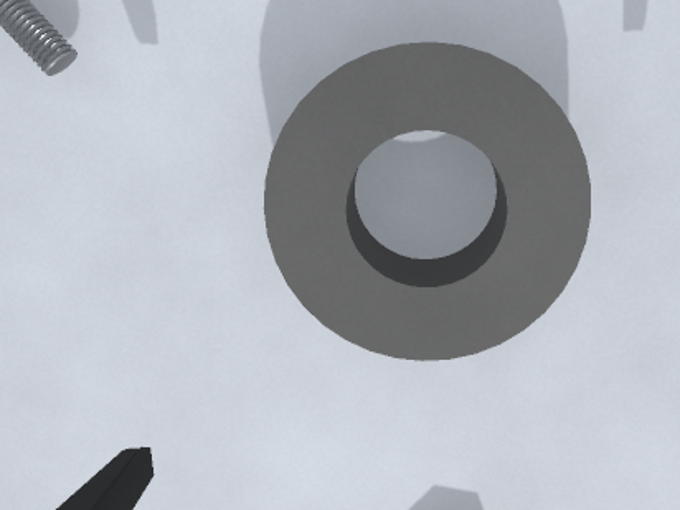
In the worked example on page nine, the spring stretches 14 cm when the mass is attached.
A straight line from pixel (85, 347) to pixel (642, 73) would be 14 cm long.
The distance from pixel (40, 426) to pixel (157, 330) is 4 cm.
